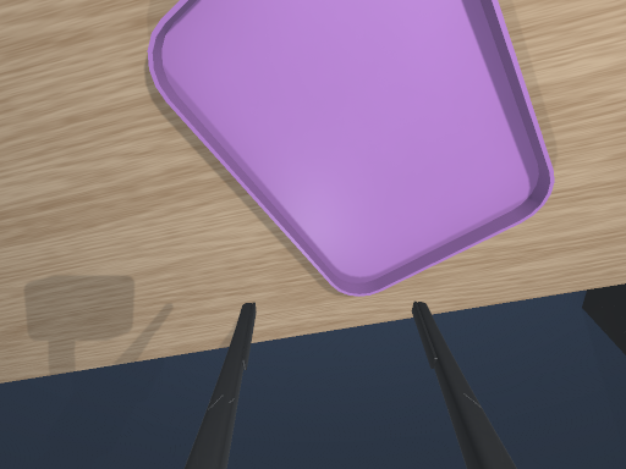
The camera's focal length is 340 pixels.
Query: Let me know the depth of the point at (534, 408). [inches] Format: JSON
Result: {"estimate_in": 86.2}
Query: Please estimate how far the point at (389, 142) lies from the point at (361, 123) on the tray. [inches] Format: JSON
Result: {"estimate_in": 1.1}
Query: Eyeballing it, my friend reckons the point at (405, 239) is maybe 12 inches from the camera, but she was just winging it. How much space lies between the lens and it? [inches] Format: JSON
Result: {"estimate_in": 12.7}
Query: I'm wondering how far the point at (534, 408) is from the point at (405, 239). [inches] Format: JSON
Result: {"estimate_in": 101.2}
